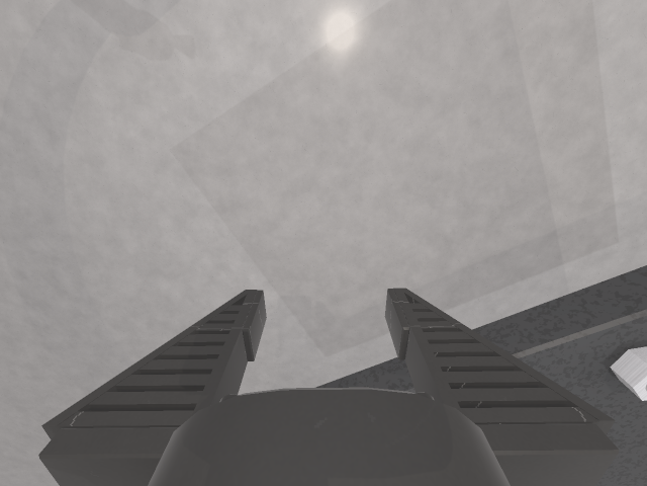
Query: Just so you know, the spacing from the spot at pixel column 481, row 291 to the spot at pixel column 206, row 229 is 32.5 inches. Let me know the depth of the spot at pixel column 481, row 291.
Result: 32.7 inches
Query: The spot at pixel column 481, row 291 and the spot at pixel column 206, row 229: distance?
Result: 32.5 inches
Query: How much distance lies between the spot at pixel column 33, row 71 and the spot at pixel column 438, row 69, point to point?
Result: 34.7 inches
